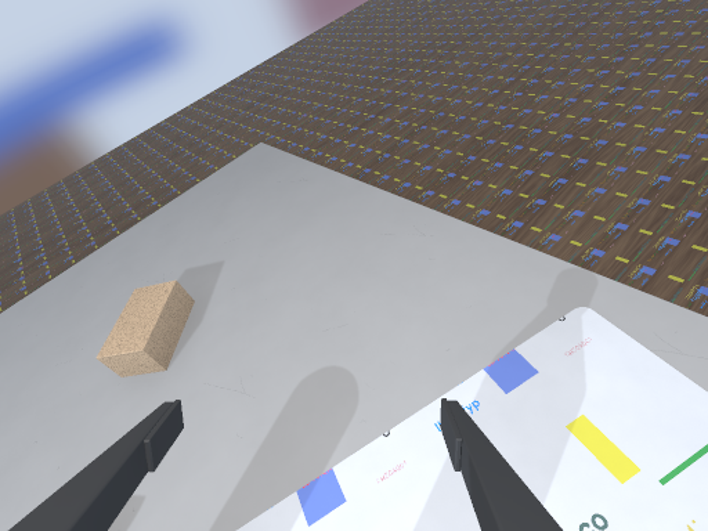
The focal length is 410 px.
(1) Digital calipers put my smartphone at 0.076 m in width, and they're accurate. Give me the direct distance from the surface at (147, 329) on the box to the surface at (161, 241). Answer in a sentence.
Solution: I get 0.284 m.
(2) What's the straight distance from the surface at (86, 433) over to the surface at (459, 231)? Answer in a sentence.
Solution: The distance is about 0.5 m.
